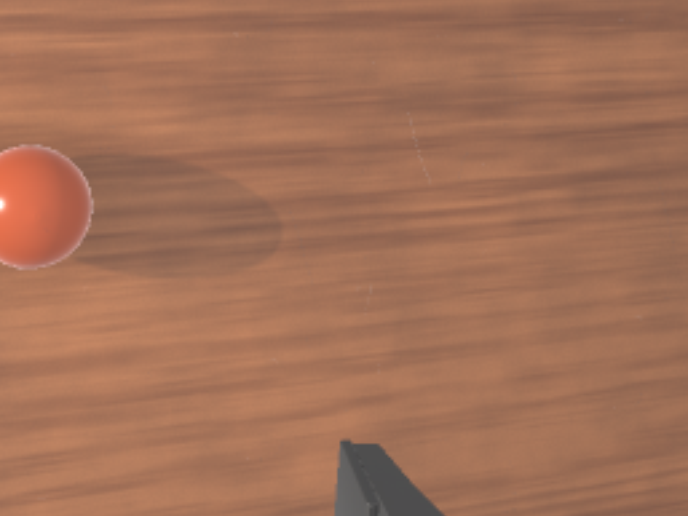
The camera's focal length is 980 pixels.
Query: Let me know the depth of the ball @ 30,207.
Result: 0.323 m
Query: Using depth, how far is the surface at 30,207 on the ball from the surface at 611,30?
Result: 0.273 m
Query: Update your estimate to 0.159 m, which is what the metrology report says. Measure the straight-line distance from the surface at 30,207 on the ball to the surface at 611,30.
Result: 0.159 m
